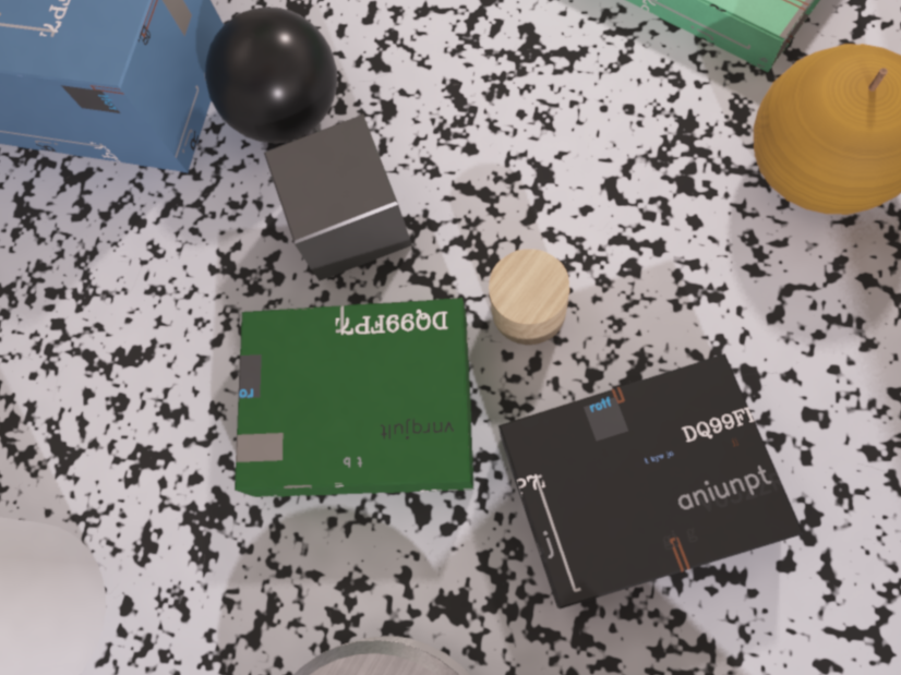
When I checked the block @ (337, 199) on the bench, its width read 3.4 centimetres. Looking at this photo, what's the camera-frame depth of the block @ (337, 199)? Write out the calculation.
True span = 3.4 cm (your figure)
Opposite edges: (286, 218), (388, 179)
Apparent span = √((388 - 286)² + (218 - 179)²) = 109 px
Focal length ≈ 840 px
Distance = focal length · true span / apparent span = 840 · 3.4 / 109 = 26.2 cm
